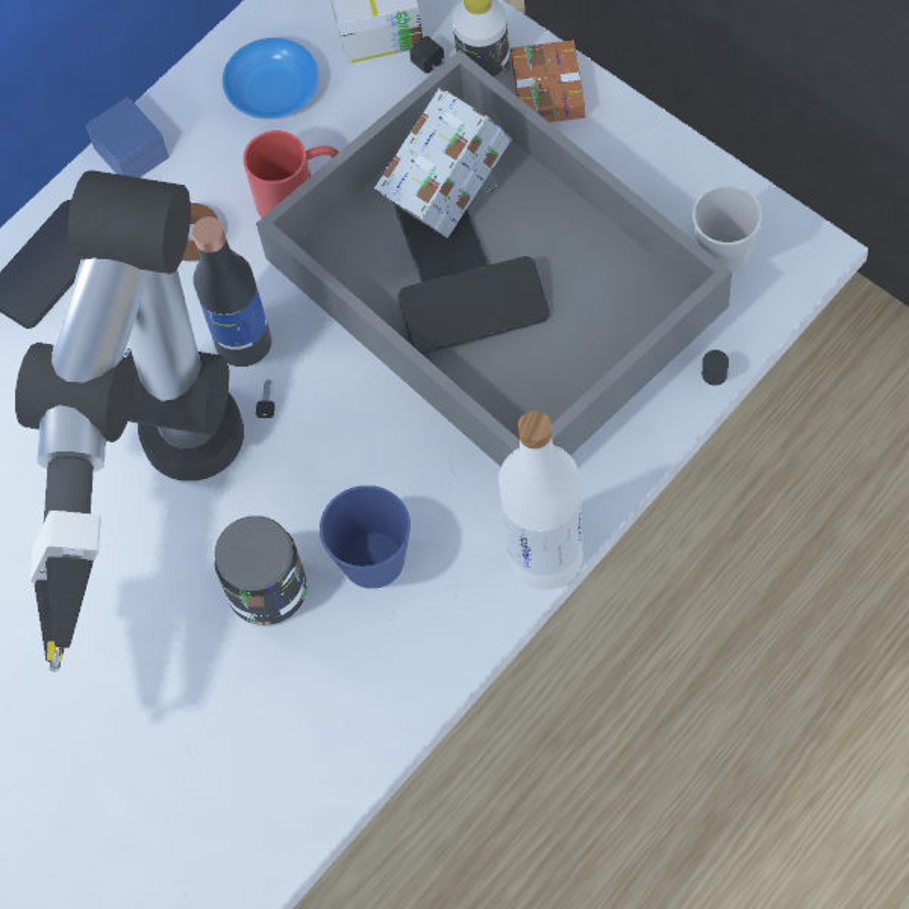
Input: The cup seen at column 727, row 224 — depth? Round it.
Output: 2.5 m.
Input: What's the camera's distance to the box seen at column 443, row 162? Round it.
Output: 2.4 m.
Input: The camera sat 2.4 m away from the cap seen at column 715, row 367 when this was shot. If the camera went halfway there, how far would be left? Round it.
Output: 1.2 m.
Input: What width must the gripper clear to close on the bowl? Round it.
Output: 0.1 m.
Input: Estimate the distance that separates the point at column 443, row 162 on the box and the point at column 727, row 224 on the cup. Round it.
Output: 0.3 m.
